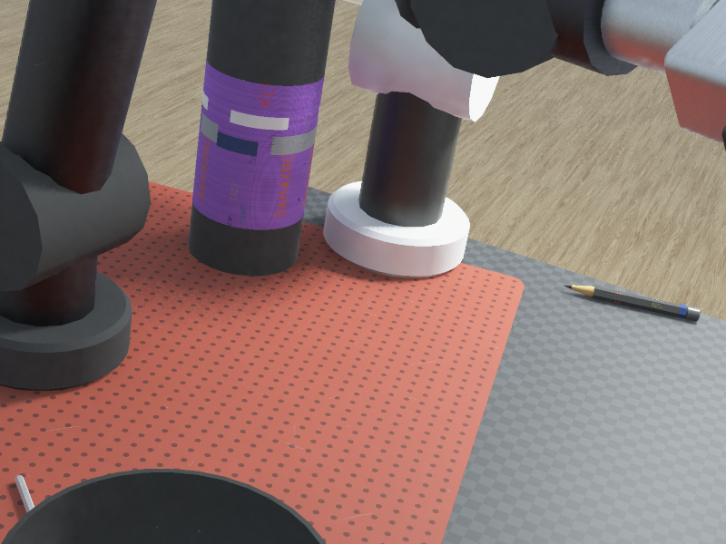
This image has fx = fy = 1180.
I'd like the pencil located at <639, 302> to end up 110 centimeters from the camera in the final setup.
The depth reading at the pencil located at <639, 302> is 96.3 centimeters.
